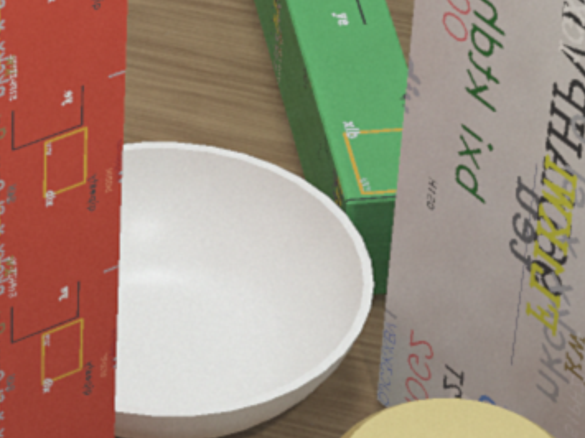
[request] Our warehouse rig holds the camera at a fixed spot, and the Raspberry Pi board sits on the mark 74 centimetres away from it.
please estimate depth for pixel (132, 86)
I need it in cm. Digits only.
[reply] 128
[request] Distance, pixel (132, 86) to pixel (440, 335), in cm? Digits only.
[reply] 21.4
